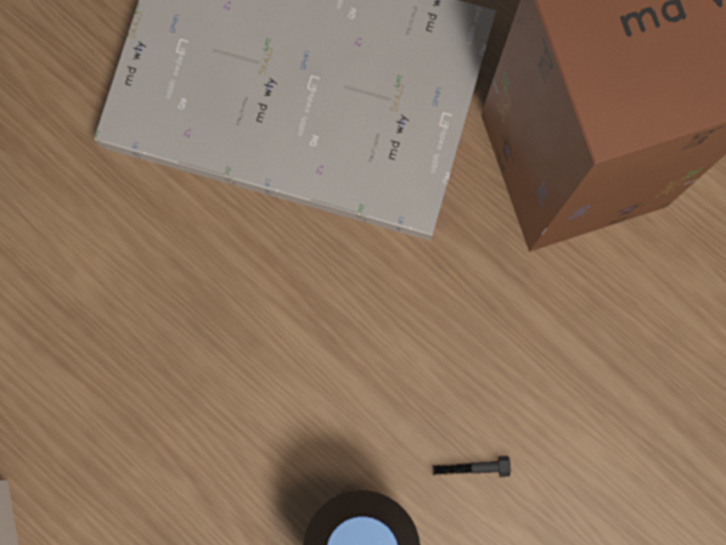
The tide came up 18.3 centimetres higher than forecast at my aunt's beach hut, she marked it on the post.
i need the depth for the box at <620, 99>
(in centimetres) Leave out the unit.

54.3

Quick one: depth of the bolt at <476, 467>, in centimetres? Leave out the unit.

71.5

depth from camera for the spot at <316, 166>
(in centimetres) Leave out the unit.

72.8

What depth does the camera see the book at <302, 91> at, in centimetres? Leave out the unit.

73.4

